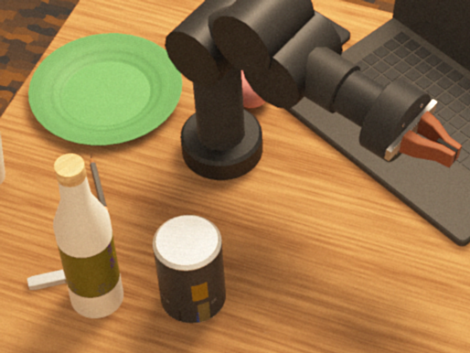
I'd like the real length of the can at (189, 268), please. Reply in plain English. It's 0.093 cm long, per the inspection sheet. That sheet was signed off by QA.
About 12 cm, going by the photo. Is 0.093 cm a typo?
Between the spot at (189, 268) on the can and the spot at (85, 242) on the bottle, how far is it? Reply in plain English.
It comes to 11 cm.
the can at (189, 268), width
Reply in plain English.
My estimate is 7 cm.
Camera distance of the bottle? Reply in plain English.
141 cm, roughly.
